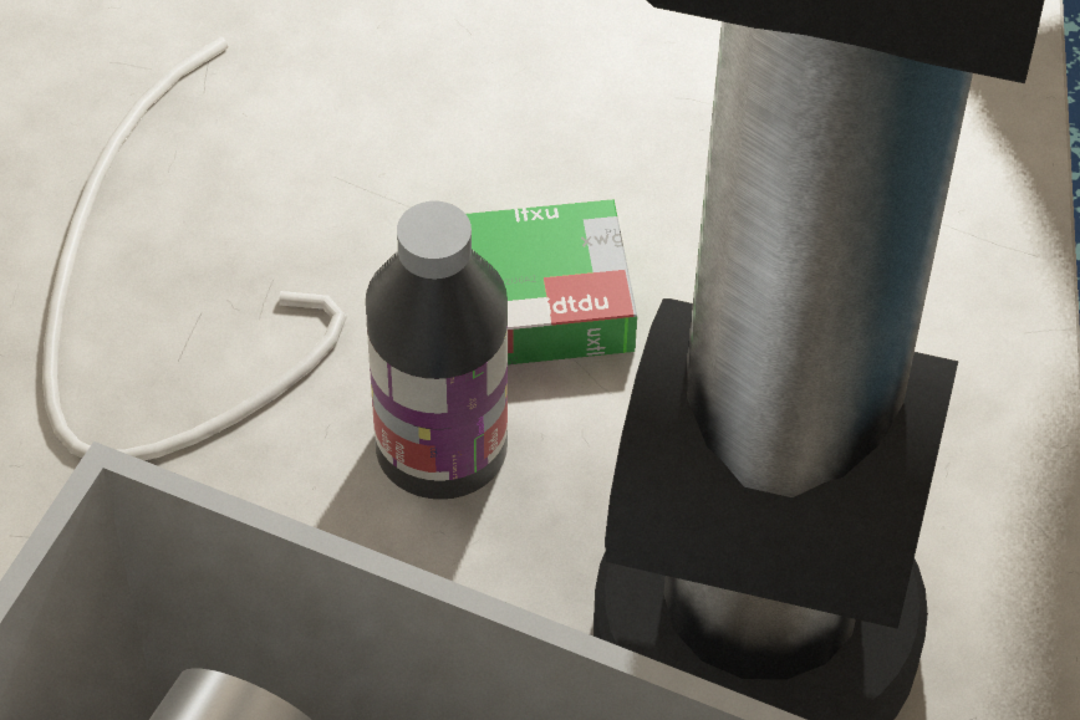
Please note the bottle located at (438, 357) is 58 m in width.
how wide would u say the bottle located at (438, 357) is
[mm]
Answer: I think there's been a mix-up: it looks like 58 mm, not 58 m.
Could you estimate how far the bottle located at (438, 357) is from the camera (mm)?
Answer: Somewhere near 1111 mm.
